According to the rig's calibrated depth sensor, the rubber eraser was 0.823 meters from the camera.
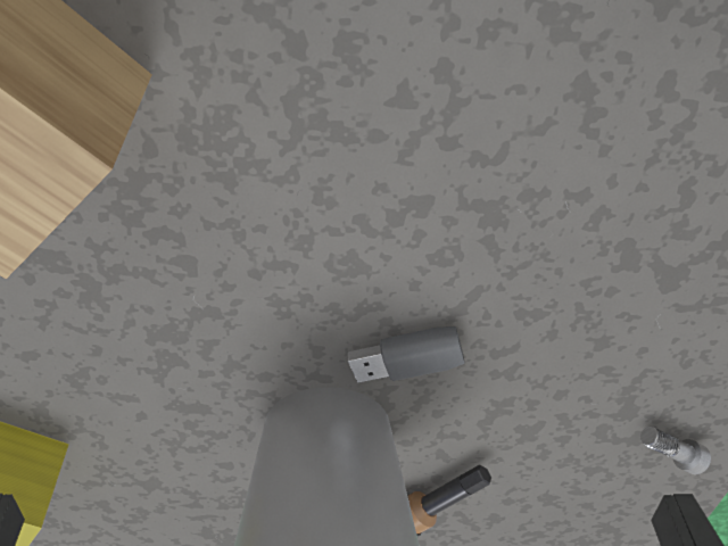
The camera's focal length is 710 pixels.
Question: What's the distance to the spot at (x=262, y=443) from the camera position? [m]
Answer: 0.257

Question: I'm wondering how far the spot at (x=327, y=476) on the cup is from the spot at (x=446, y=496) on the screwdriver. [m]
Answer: 0.083

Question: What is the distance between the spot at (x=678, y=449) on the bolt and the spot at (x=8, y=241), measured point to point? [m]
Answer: 0.246

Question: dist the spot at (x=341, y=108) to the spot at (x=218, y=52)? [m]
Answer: 0.034

